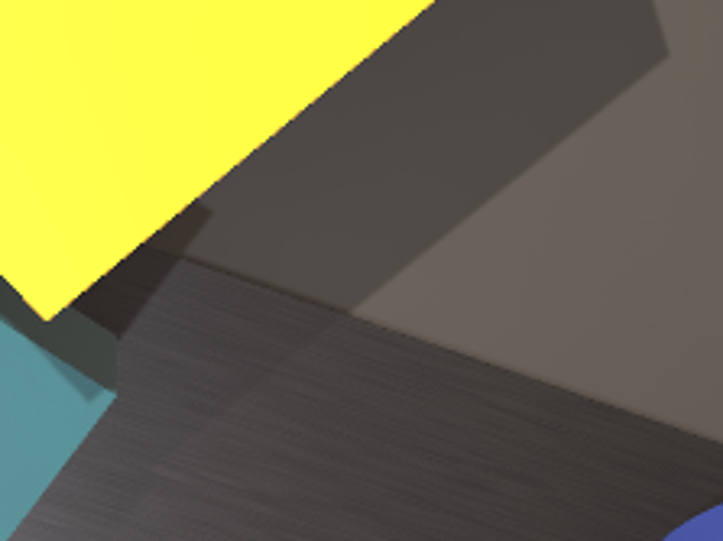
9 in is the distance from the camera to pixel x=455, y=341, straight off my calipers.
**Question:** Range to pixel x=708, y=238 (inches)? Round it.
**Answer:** 9 in

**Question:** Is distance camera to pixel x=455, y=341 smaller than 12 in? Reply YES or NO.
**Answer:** YES

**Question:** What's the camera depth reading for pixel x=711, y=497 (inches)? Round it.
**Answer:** 10 in

